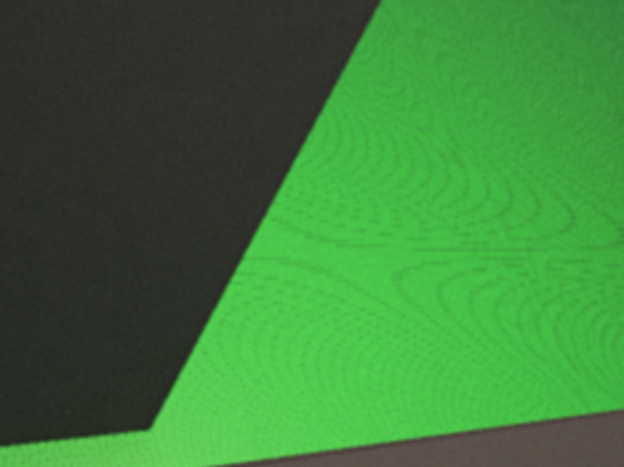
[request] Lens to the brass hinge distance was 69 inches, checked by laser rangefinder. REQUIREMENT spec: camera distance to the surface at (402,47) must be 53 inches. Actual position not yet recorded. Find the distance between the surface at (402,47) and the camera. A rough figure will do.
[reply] 68 inches
